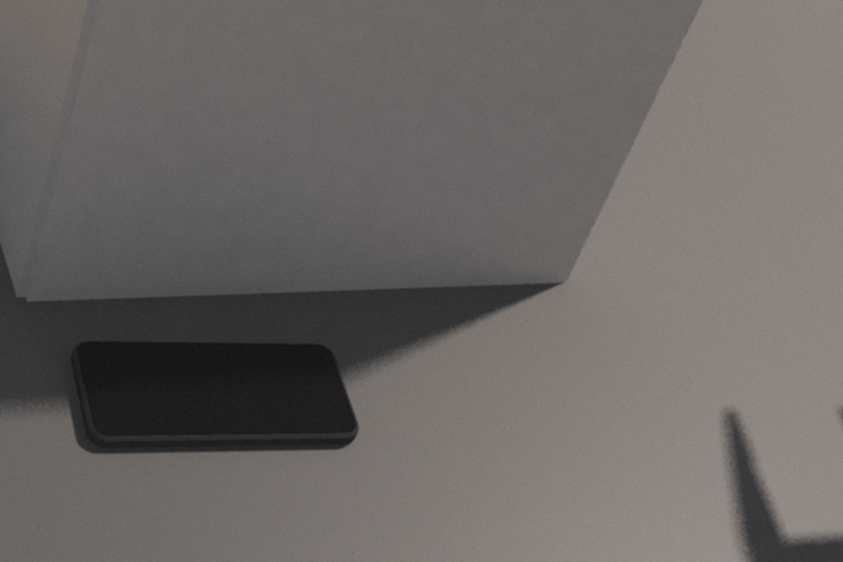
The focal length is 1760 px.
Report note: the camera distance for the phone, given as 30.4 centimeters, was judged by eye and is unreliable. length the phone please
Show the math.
Depth ≈ 91.8 cm
Edges: (77, 394), (347, 394)
Apparent span = 347 - 77 = 270 px
Physical span = depth * apparent span / focal length = 91.8 * 270 / 1760 = 14.1 cm
